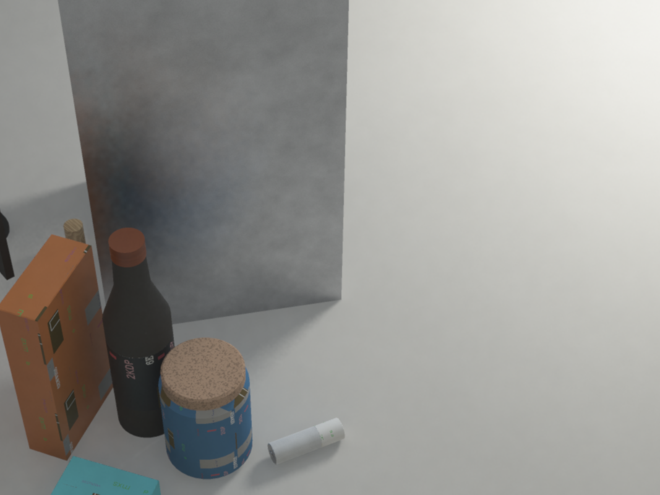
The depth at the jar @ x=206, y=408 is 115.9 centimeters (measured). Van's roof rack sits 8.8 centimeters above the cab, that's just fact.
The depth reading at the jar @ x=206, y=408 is 115.9 centimeters.
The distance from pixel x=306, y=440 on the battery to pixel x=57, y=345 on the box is 24.6 centimeters.
